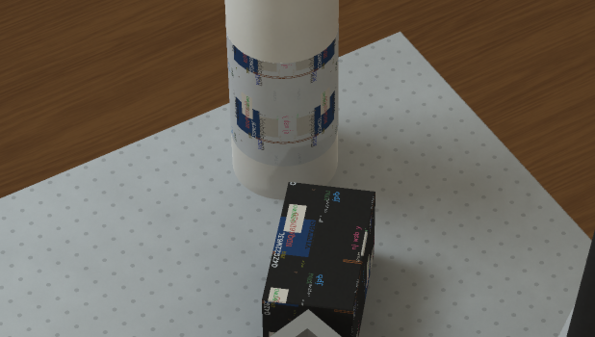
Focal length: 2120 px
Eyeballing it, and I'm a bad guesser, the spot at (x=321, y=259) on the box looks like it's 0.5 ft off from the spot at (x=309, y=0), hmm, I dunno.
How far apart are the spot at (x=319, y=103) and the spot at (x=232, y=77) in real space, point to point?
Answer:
roughly 0.2 ft
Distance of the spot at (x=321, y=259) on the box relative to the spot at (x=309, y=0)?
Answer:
Roughly 0.6 ft in a straight line.
